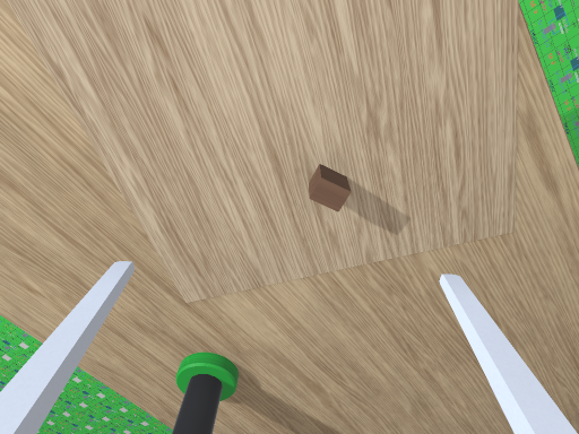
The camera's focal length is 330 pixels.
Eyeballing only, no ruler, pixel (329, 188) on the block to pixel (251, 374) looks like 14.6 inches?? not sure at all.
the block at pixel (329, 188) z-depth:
12.2 inches
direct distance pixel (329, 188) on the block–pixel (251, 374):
13.4 inches
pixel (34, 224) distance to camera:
15.2 inches
